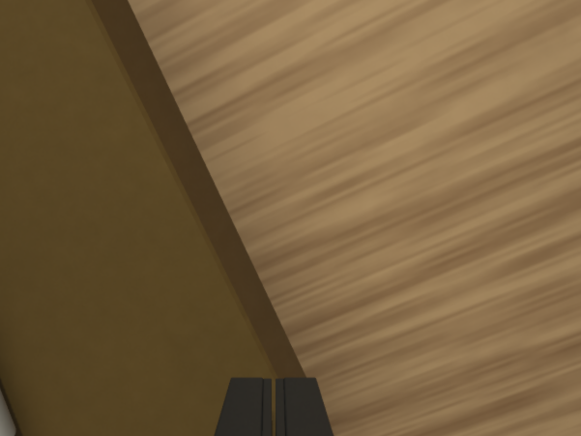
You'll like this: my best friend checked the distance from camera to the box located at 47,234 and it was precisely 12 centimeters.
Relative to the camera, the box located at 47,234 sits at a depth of 12 centimeters.
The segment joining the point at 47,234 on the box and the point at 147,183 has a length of 2.4 centimeters.
